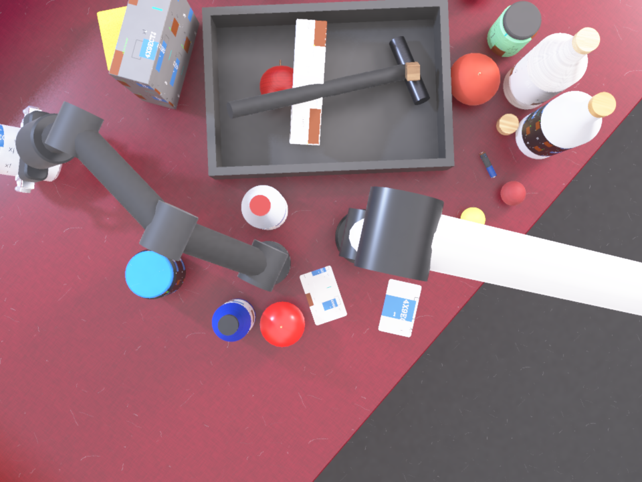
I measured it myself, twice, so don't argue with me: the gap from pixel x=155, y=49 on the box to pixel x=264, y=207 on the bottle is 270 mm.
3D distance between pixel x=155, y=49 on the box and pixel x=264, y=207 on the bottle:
270 mm.
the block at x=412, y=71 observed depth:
1274 mm.
